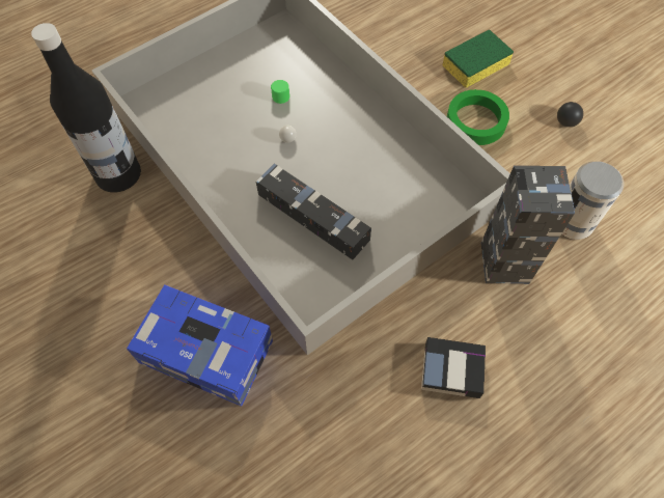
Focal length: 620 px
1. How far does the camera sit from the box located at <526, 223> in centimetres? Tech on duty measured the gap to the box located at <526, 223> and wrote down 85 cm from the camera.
85 cm
